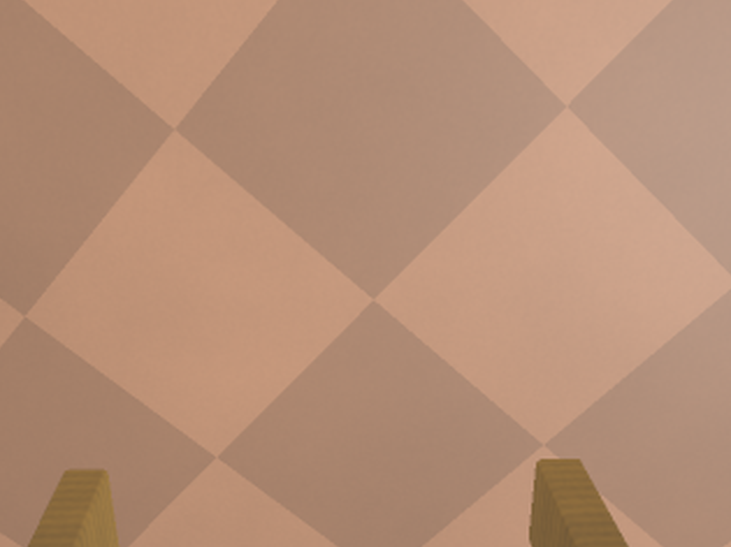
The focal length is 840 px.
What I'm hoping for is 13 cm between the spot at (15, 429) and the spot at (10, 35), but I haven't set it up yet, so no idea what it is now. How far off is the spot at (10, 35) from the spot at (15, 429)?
Roughly 7 cm.
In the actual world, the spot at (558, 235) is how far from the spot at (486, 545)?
Roughly 6 cm.
